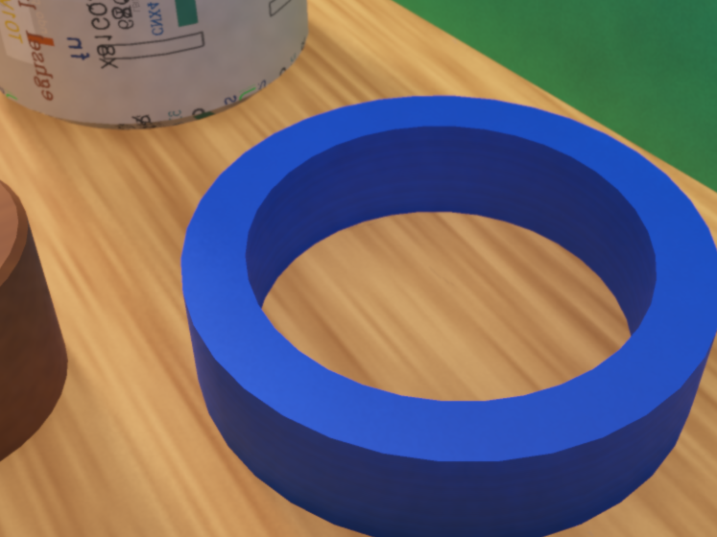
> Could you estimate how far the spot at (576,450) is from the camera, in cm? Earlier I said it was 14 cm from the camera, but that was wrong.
15.7
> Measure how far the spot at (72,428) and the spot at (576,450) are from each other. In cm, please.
9.3
